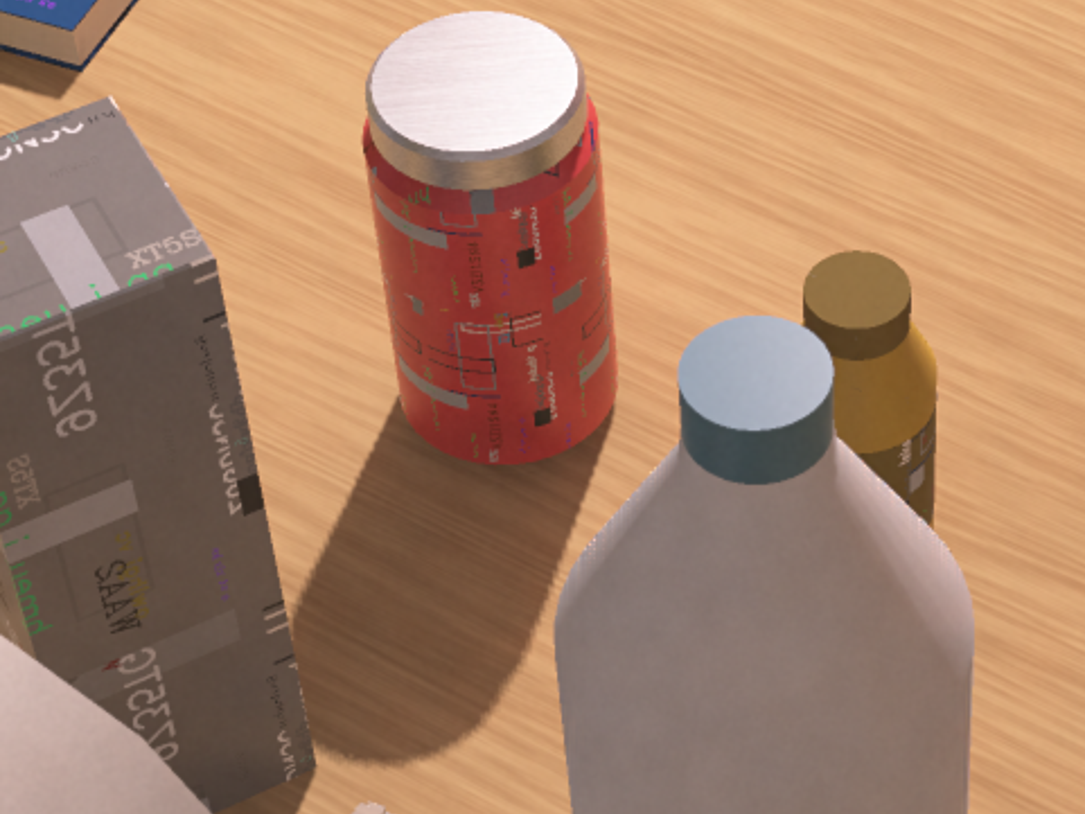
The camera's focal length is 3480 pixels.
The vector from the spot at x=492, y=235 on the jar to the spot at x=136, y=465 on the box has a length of 6 inches.
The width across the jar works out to 2.6 inches.
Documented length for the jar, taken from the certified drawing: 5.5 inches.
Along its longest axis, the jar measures 5.5 inches.
